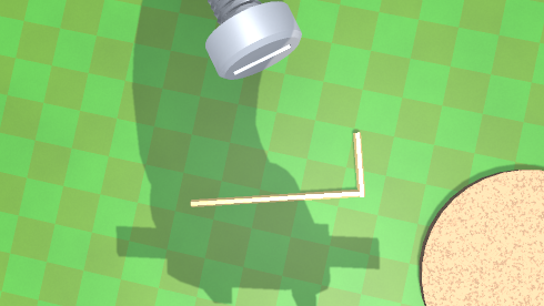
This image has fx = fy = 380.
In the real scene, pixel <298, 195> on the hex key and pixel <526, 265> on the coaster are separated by 4 in, point to point.
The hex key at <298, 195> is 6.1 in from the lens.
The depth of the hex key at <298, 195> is 6.1 in.
